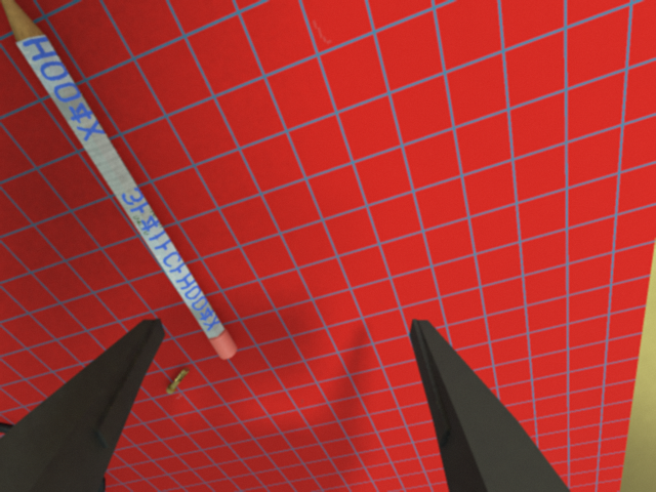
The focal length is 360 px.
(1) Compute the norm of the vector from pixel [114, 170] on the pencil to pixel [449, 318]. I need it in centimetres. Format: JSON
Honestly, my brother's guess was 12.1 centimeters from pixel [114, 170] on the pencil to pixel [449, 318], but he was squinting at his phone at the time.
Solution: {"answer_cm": 14.6}
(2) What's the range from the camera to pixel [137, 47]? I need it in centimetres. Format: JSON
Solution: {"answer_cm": 10.7}
